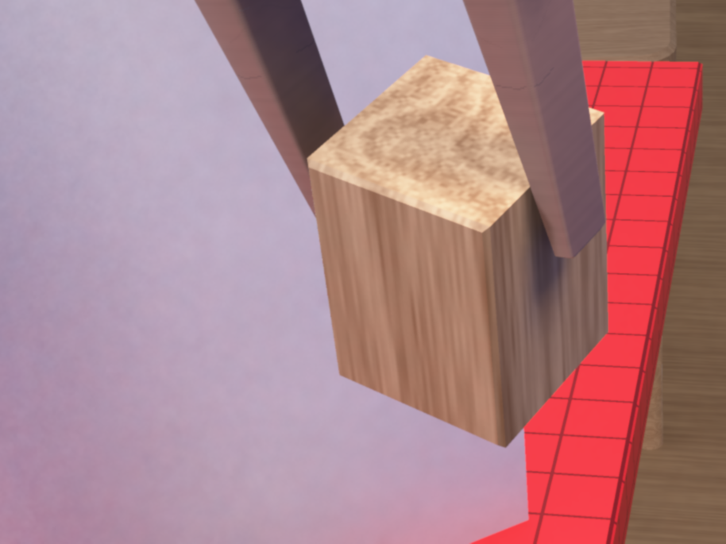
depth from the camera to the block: 362 millimetres
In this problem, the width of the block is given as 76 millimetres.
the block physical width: 76 millimetres
